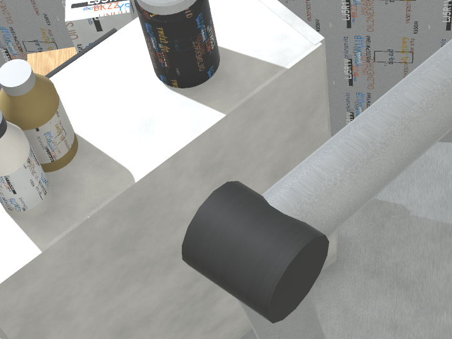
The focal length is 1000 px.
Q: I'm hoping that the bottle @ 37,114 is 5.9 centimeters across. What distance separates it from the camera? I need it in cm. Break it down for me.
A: Real size ≈ 4.4 cm
Endpoints: (17, 125), (60, 99)
Size in pixels = √((60 − 17)² + (125 − 99)²) = 50 px
Depth = focal length × real size / size in pixels = 1000 × 4.4 / 50 = 88.0 cm
